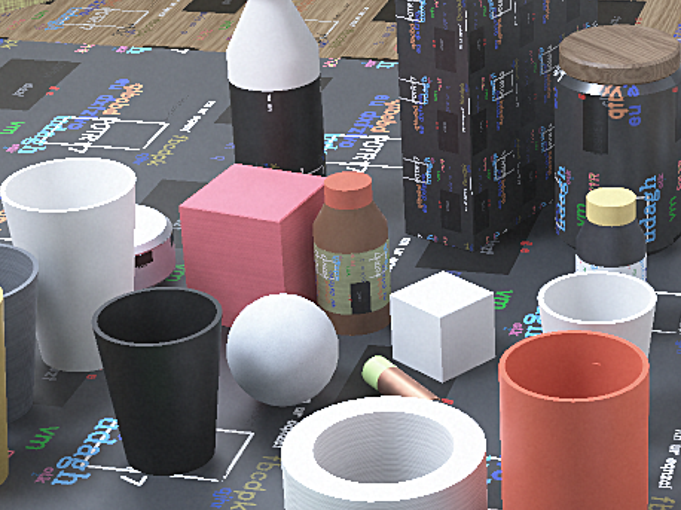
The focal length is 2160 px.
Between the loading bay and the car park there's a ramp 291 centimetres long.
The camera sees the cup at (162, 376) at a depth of 119 centimetres.
